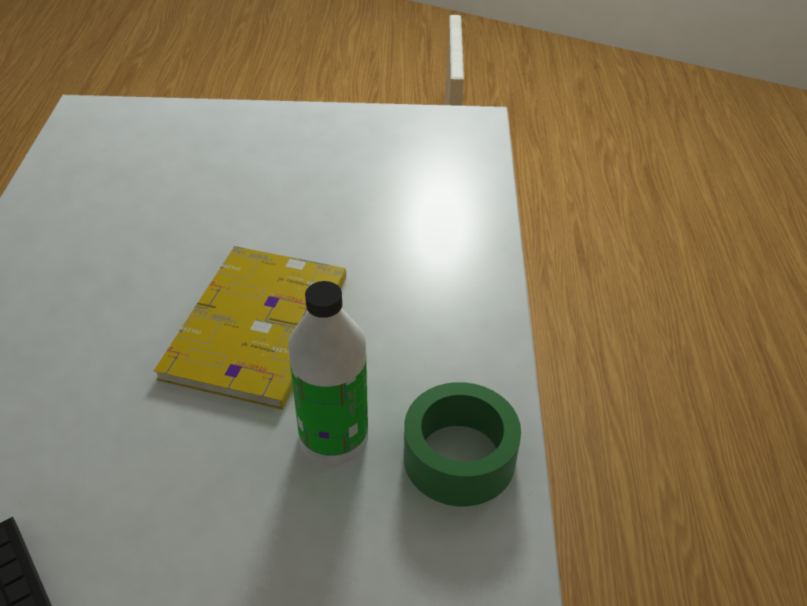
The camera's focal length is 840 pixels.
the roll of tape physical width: 0.1 m
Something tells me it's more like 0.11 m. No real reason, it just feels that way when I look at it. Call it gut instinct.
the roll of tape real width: 0.1 m
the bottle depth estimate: 0.71 m
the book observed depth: 0.91 m
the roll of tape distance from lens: 0.82 m
